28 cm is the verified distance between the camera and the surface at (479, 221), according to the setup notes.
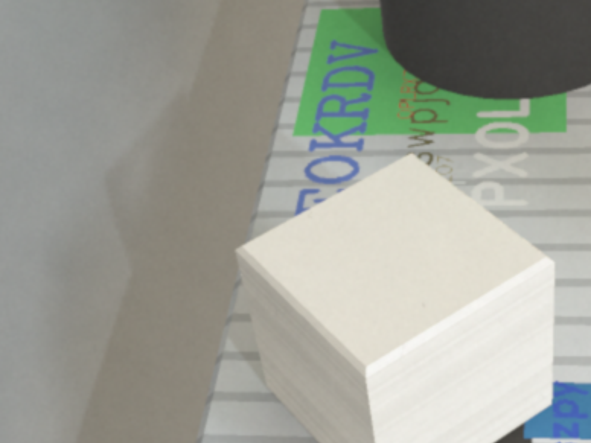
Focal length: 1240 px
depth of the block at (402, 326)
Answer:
roughly 25.9 cm
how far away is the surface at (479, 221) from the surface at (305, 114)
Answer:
roughly 13.4 cm
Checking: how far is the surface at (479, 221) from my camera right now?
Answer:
28 cm
